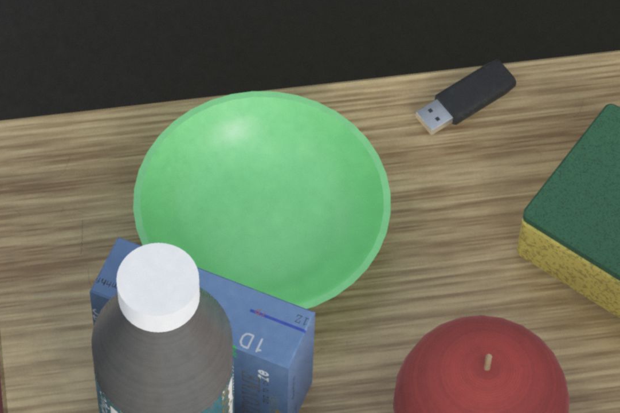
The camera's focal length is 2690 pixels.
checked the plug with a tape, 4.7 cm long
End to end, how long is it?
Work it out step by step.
Physical span = 4.7 cm (from the question)
No estimate is needed, so the answer is 4.7 cm.
